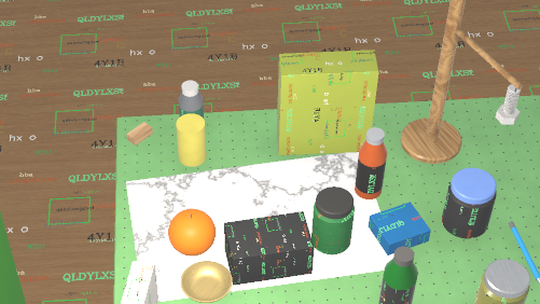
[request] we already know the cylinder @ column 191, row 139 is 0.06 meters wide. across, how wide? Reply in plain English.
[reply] 0.06 meters wide.
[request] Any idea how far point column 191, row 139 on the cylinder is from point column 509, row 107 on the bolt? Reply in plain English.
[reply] 0.65 meters
